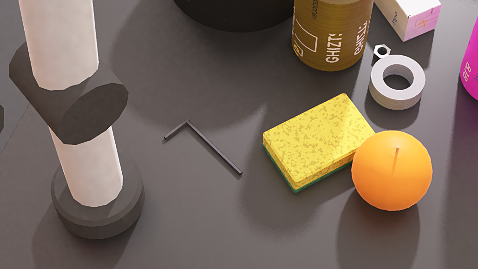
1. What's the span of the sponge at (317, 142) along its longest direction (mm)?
99 millimeters end to end.
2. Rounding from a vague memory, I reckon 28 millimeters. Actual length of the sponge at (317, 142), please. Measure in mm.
99 millimeters end to end.
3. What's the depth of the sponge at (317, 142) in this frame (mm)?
Estimated at 909 millimeters.
